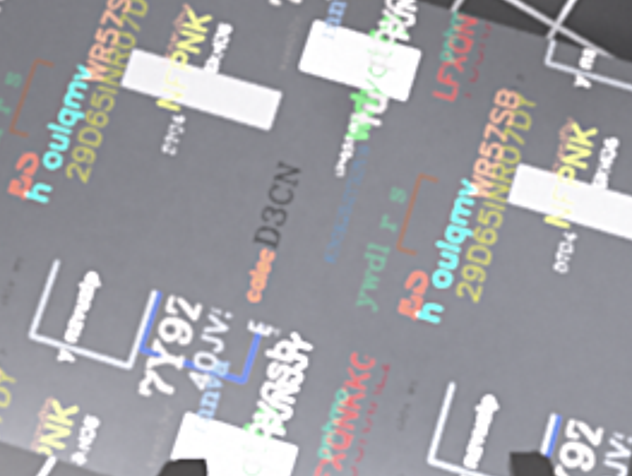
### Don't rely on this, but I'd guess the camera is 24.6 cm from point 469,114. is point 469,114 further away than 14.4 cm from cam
yes

